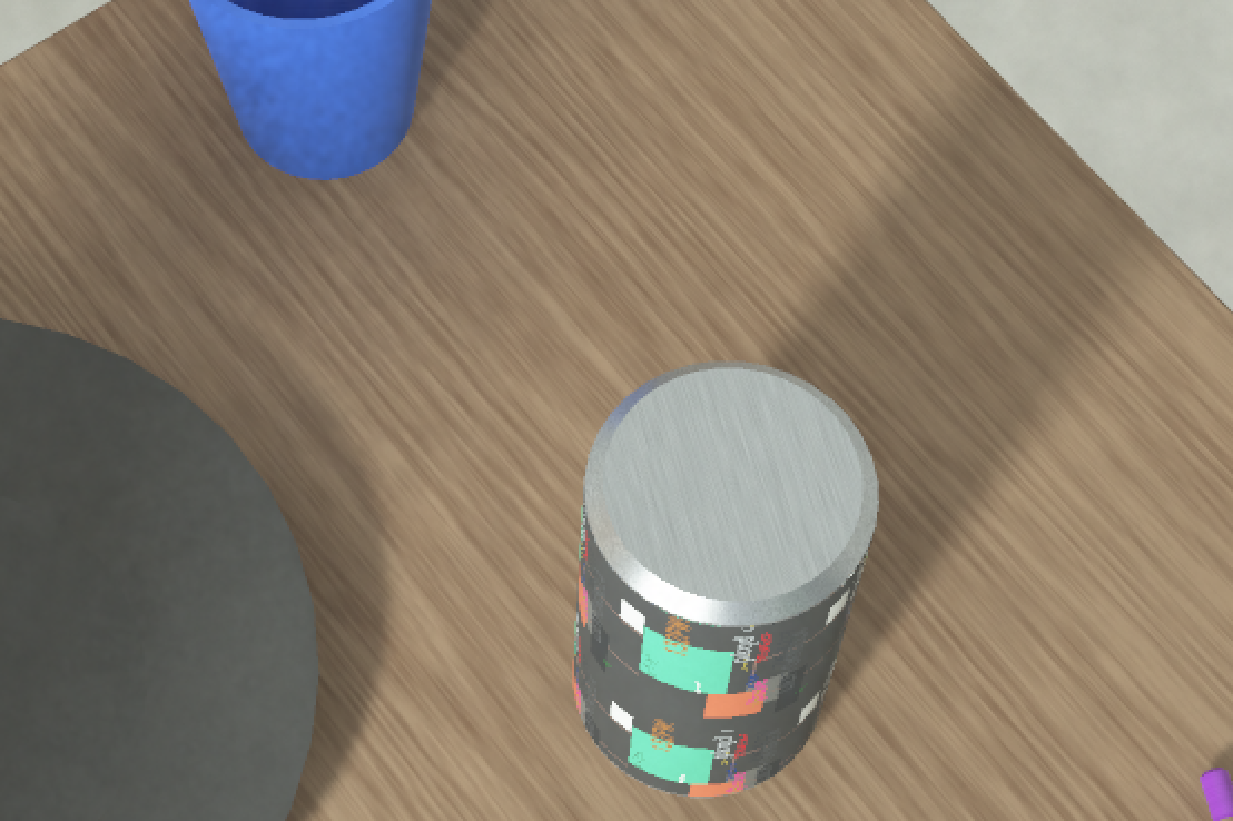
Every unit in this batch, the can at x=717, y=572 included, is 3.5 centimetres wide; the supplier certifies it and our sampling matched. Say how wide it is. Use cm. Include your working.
Actual size ≈ 3.5 cm (your figure)
So the width is 3.5 cm.
